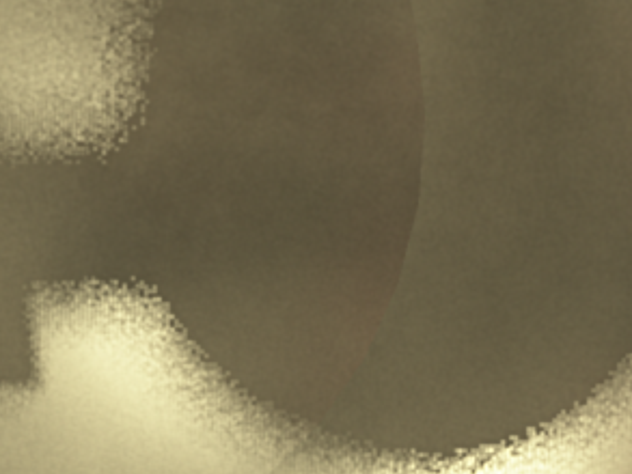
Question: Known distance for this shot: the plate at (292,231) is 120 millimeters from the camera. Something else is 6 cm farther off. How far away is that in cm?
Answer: 18 cm

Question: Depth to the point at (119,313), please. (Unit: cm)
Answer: approximately 12.2 cm

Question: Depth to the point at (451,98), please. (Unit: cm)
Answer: approximately 11.5 cm

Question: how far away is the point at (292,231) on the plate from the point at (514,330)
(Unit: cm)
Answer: approximately 3.4 cm

